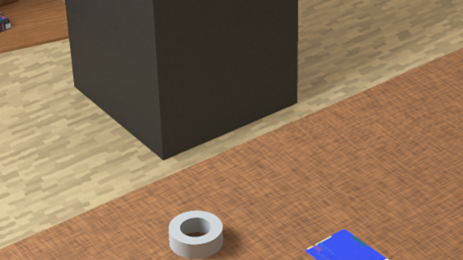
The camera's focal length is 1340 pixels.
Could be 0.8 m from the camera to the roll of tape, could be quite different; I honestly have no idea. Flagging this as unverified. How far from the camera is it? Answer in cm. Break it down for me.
True span ≈ 5.3 cm
Edge pixels: (169, 235), (222, 235)
Span in the image = 222 - 169 = 53 px
Distance from the camera = focal length · true span / span in the image = 1340 · 5.3 / 53 = 134.0 cm
